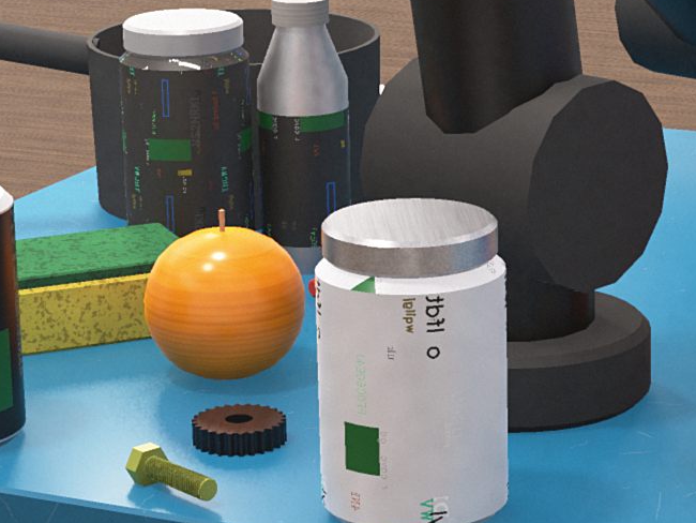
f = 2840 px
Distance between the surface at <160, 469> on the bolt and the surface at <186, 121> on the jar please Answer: ~31.2 centimetres
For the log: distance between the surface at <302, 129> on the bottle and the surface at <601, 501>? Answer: ~37.8 centimetres
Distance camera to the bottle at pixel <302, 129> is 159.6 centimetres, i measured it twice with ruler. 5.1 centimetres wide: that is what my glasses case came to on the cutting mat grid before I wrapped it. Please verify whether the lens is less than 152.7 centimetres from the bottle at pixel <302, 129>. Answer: no
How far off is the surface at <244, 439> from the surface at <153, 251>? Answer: ~21.6 centimetres
